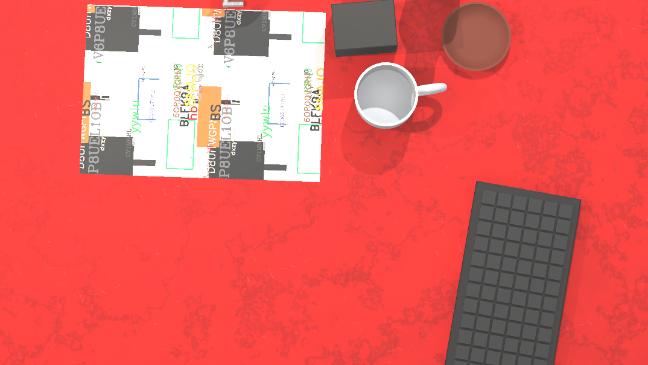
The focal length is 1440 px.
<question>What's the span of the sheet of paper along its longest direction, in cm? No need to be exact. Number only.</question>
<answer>30</answer>
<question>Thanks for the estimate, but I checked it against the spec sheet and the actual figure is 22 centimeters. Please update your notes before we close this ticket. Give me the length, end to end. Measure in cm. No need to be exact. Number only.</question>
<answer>22</answer>
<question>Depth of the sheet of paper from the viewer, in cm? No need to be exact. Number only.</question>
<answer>132</answer>
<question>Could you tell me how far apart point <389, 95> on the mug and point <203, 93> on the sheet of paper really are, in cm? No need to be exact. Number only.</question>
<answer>17</answer>
